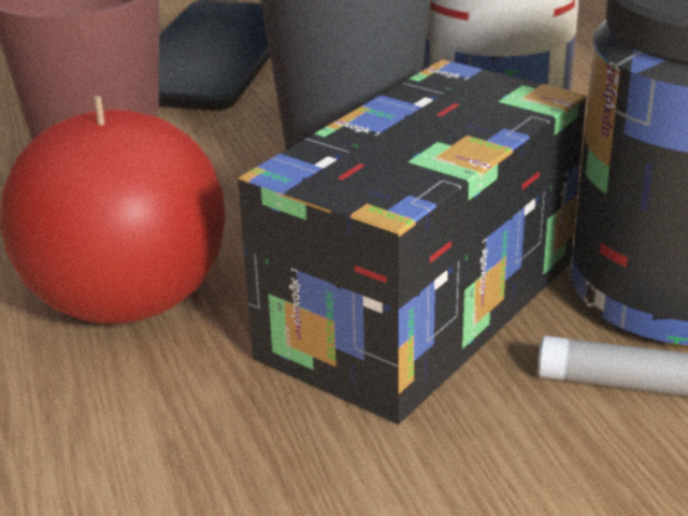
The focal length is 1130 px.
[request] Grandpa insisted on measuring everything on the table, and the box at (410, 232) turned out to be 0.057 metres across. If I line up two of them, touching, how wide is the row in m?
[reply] 0.114m.
